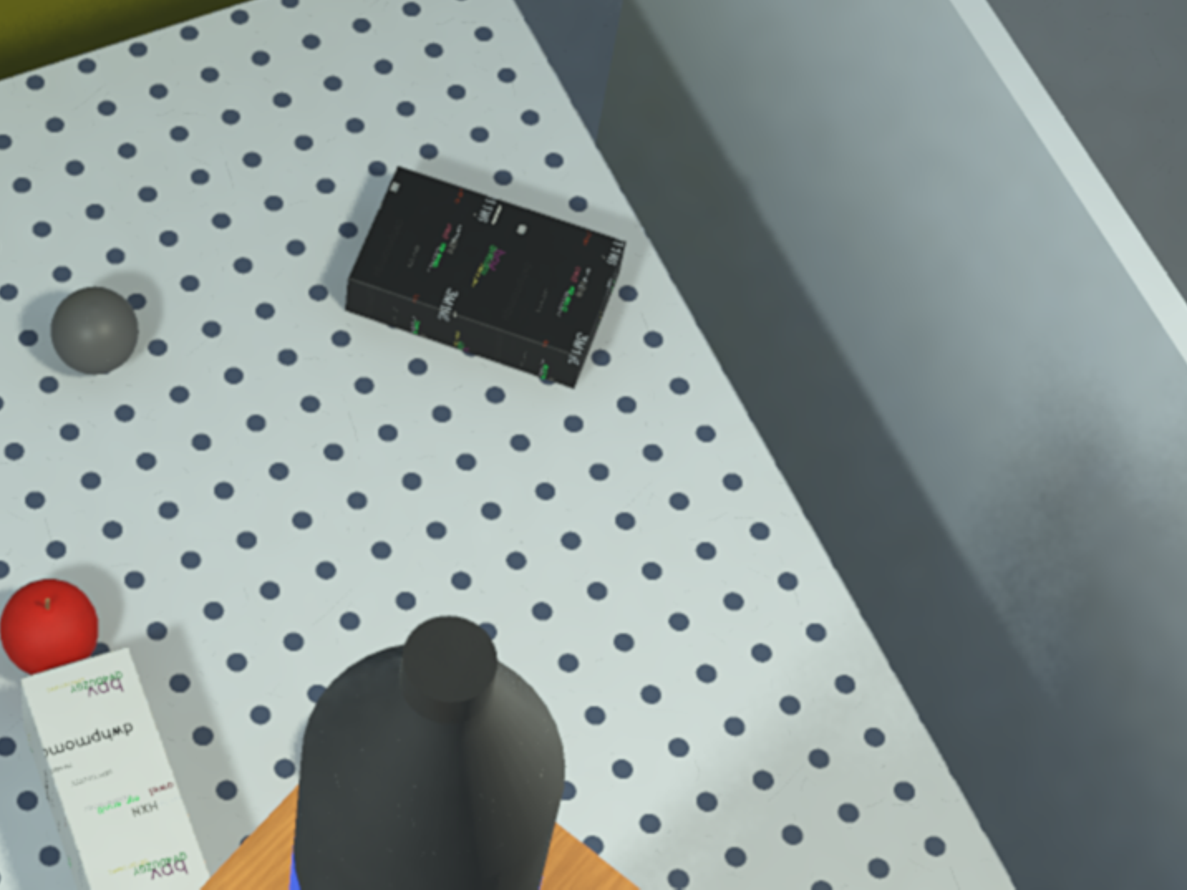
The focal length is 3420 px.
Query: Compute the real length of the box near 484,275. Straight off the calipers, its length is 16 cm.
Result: 16 cm
